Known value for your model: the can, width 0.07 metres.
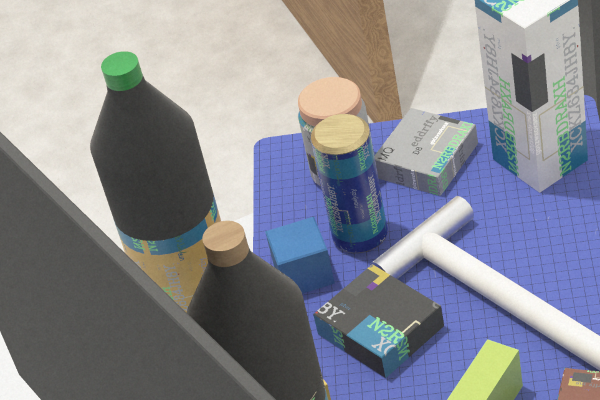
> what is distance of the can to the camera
Roughly 2.07 metres
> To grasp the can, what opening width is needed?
0.07 metres
